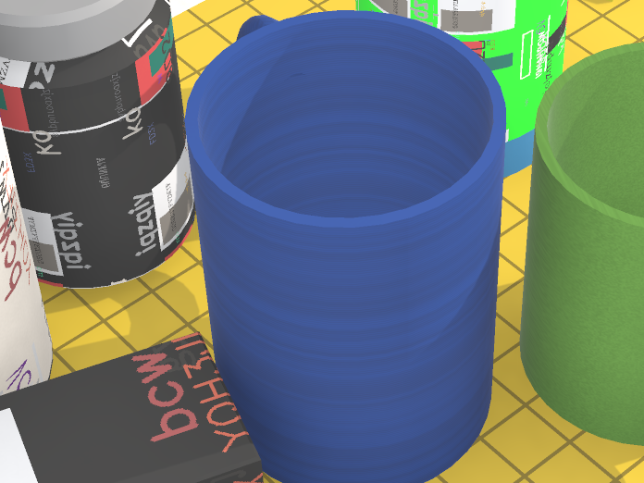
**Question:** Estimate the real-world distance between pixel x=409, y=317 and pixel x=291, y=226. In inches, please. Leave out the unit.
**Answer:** 1.6

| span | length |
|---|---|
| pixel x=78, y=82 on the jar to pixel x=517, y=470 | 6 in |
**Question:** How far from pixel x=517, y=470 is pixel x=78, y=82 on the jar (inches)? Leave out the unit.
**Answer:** 6

